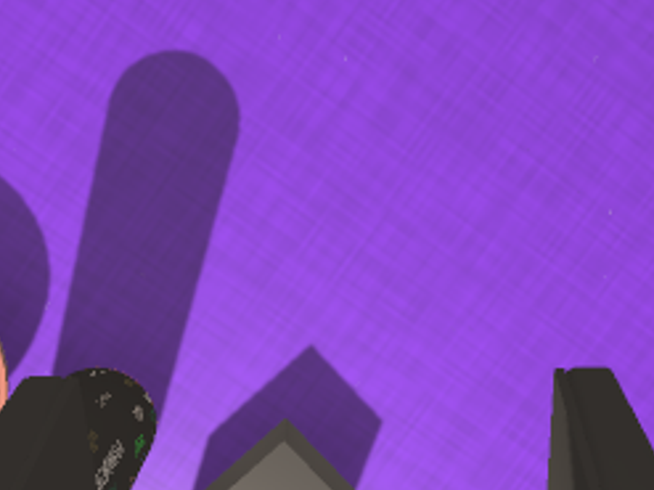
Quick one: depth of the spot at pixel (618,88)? About 47.7 centimetres
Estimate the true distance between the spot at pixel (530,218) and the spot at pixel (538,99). About 5.5 centimetres
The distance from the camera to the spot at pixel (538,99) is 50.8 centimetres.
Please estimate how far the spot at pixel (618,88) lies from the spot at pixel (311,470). About 23.9 centimetres
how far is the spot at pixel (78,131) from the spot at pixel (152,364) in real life About 11.9 centimetres
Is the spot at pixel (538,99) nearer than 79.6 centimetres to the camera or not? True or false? True
